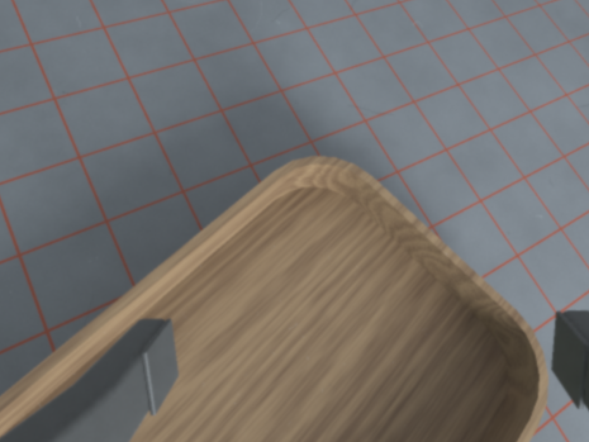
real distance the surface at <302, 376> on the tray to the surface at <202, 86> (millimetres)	145
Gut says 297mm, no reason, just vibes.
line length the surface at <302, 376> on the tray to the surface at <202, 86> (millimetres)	145
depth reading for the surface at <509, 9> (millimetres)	286
